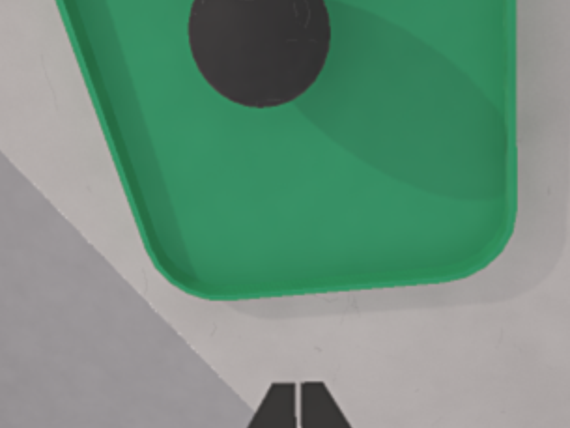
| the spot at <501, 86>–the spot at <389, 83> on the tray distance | 1.4 inches |
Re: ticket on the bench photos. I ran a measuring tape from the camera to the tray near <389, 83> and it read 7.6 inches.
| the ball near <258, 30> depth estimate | 6.1 inches |
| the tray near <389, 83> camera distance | 7.6 inches |
